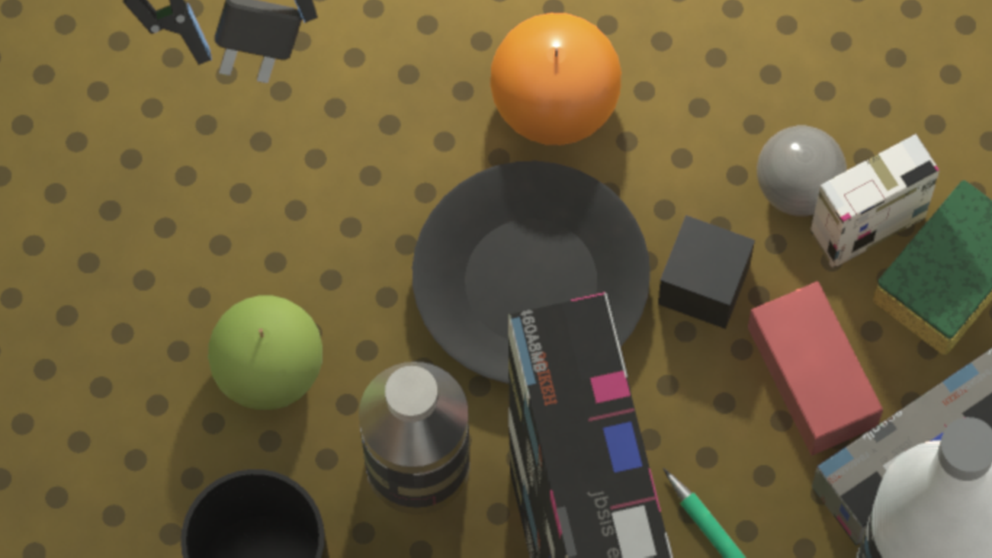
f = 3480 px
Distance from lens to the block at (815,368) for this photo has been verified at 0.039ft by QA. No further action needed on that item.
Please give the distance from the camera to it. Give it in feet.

It looks closer to 7ft, so I'd double-check that 0.039ft.

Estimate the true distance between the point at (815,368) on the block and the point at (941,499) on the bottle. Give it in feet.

0.8ft

